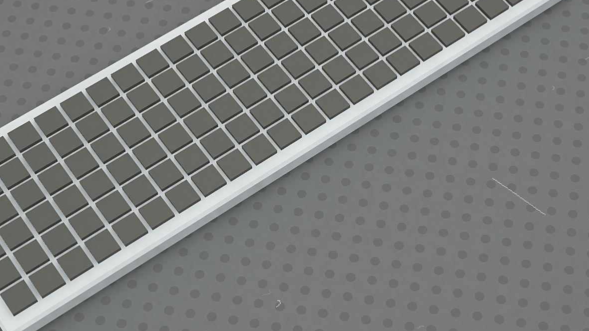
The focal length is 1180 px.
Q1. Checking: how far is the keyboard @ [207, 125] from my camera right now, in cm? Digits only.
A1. 74.5

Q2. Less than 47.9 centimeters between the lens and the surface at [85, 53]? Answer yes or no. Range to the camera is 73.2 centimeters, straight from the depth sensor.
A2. No

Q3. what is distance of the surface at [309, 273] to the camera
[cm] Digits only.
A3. 65.4

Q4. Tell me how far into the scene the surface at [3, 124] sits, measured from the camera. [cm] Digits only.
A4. 70.7

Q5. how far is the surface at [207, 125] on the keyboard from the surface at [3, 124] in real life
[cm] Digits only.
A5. 12.5

